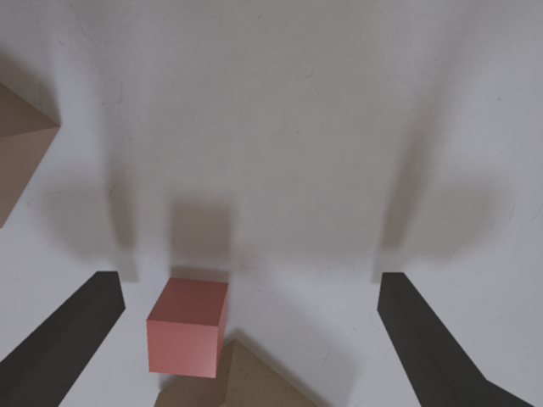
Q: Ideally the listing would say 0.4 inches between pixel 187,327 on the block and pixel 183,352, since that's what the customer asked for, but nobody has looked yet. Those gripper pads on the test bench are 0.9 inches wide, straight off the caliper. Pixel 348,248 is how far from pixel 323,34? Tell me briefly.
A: Roughly 3.1 inches.
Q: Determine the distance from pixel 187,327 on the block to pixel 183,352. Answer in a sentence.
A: It's about 0.5 inches.
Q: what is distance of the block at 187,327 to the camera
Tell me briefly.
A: Approximately 4.2 inches.
